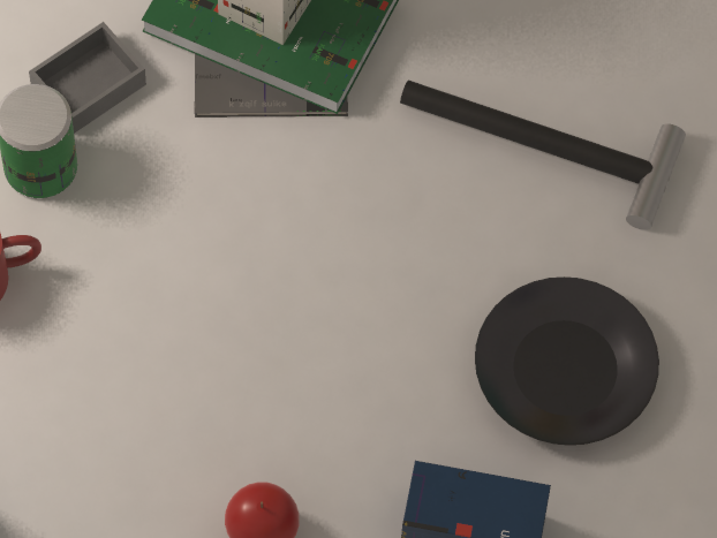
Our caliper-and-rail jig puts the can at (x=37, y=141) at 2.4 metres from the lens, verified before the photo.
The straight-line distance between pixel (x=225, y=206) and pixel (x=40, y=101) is 0.17 metres.
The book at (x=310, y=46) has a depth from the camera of 2.51 metres.
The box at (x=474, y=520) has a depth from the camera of 2.3 metres.
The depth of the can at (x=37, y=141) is 2.4 metres.
